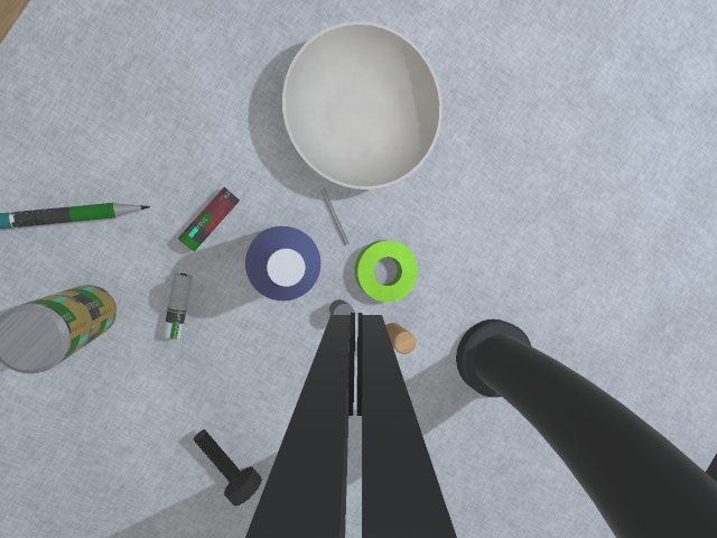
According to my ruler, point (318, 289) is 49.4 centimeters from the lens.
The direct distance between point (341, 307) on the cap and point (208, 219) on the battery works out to 14.8 centimeters.
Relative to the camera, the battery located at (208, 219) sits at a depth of 44.9 centimeters.
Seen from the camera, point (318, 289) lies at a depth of 49.4 centimeters.
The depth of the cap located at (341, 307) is 47 centimeters.
